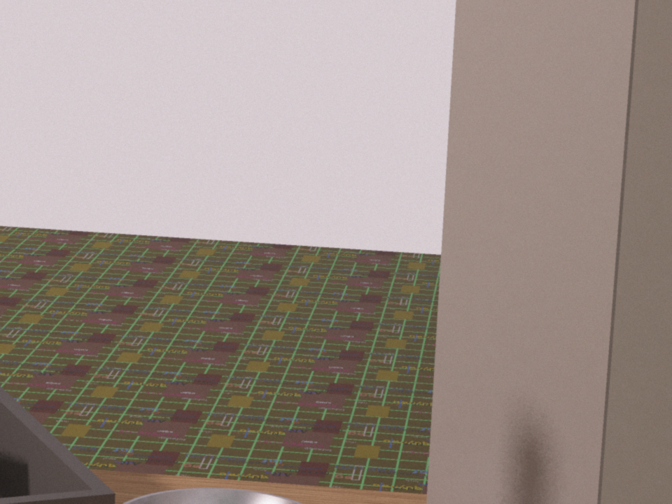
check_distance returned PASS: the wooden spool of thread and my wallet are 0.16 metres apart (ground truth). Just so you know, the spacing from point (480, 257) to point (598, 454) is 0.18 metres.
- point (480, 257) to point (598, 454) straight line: 0.18 metres
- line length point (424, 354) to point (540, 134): 3.53 metres
